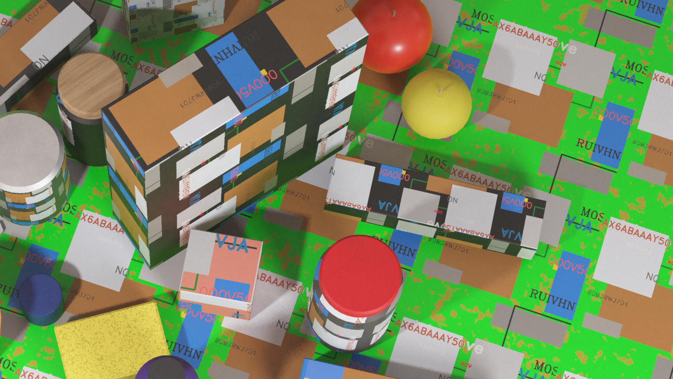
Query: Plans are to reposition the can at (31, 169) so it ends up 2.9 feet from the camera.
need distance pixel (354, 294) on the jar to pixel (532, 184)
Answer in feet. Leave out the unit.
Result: 0.9
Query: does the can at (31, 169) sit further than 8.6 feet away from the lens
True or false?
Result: false
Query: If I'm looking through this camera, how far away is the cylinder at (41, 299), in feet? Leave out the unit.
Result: 6
